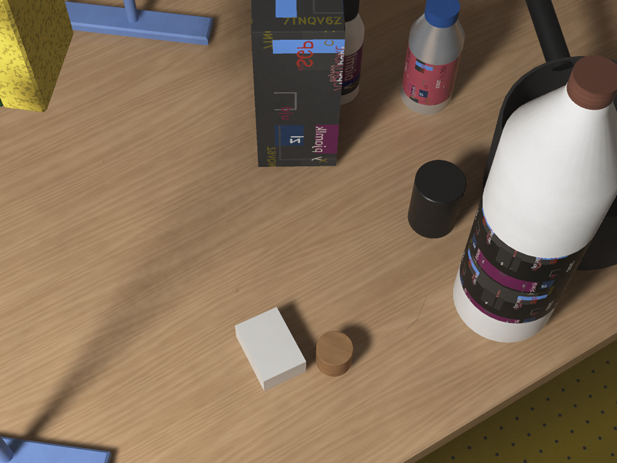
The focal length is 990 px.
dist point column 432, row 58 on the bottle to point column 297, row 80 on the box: 14.5 cm.
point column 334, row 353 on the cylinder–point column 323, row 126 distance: 20.5 cm.
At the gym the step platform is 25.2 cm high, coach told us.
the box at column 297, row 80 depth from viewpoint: 82.2 cm.
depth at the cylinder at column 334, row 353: 81.5 cm.
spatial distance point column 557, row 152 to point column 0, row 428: 49.4 cm.
